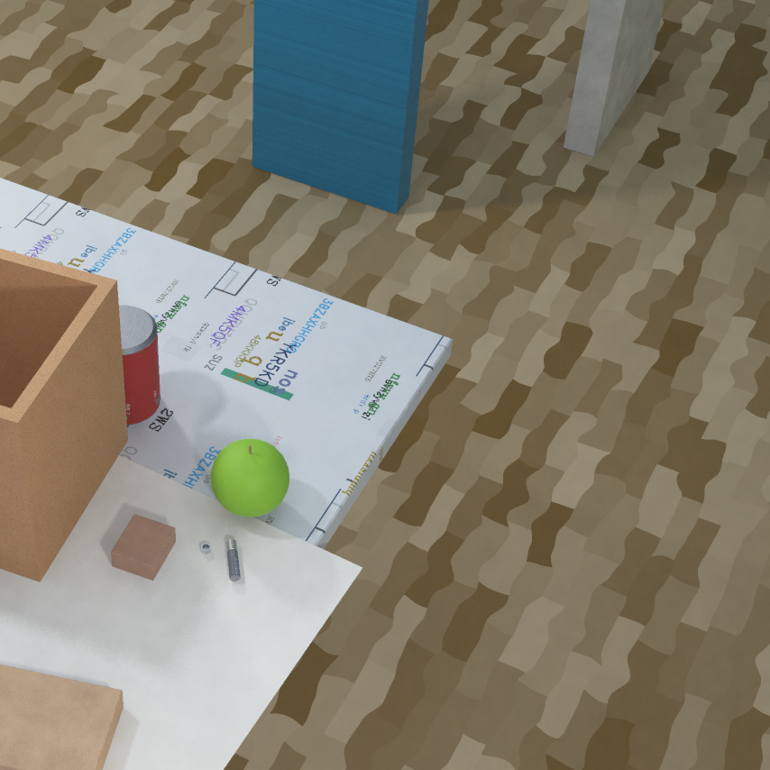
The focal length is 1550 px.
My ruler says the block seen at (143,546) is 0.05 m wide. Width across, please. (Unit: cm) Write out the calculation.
Real span = 5.0 cm (from the question)
There's nothing to calculate: the width is 5.0 cm.
